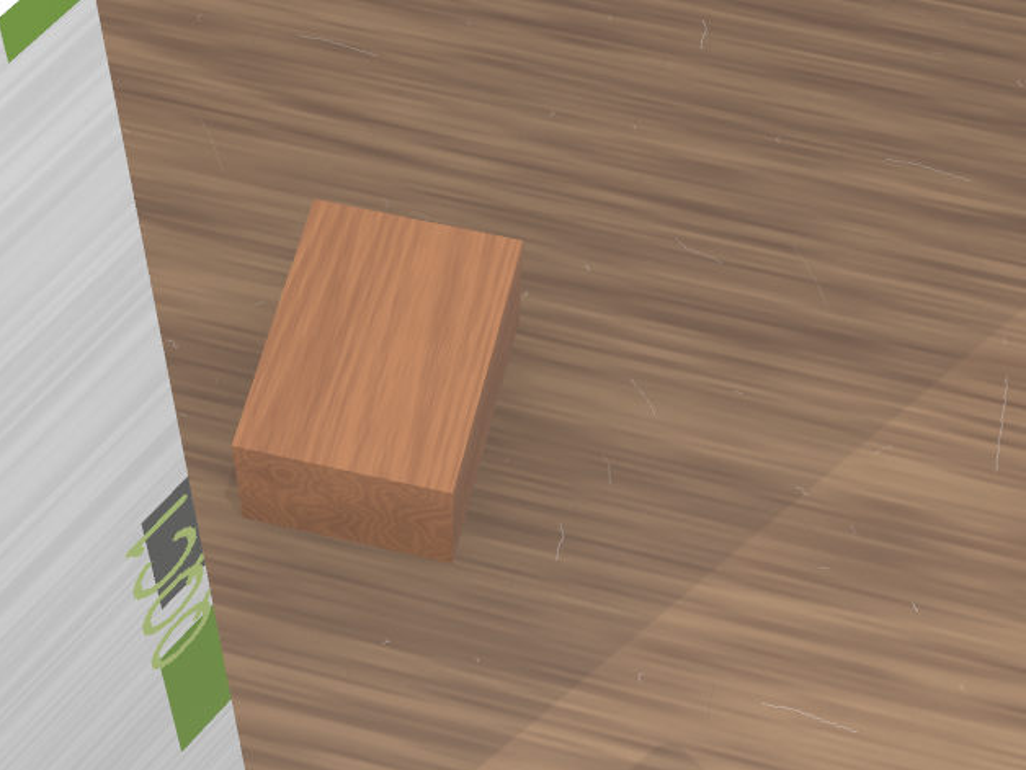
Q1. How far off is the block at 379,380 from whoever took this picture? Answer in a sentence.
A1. The scene depth at the block at 379,380 is 52.4 cm.

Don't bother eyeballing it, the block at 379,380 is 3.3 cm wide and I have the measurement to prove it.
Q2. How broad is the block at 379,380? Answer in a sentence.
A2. Edge to edge, the block at 379,380 spans 3.3 cm.

